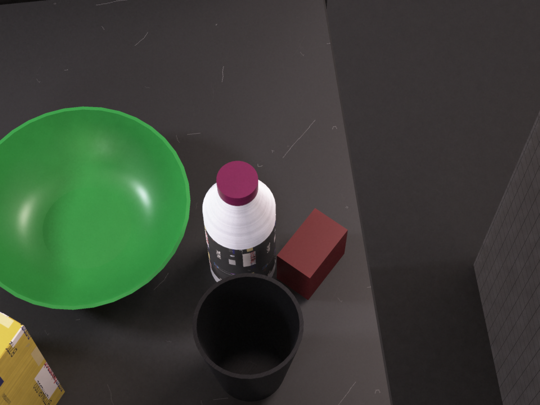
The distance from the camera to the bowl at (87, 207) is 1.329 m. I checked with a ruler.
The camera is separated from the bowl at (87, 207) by 1.329 m.
